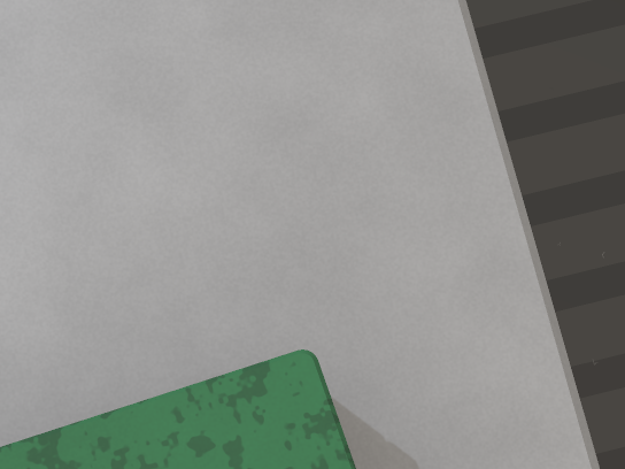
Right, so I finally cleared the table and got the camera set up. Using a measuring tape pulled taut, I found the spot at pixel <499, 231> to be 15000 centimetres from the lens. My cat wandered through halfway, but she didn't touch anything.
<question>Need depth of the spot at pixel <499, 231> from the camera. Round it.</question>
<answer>I think there's been a mix-up: it looks like 65 centimetres, not 15000 centimetres.</answer>
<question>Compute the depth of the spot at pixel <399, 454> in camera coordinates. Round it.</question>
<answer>The spot at pixel <399, 454> sits about 64 centimetres away.</answer>
